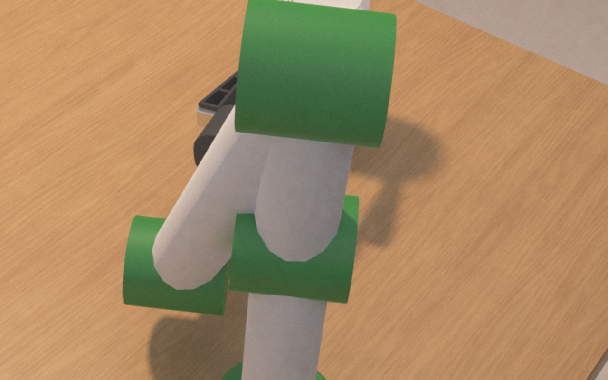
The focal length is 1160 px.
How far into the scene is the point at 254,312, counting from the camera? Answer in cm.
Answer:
Close to 74.2 centimetres.
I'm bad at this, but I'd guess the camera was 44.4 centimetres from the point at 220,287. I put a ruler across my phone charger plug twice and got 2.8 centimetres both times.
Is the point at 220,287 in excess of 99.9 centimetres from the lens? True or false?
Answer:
false
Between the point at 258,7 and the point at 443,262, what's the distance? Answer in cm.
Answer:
I'd say 47.9 centimetres.
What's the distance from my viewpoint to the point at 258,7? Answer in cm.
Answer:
Its depth is about 56.2 centimetres.
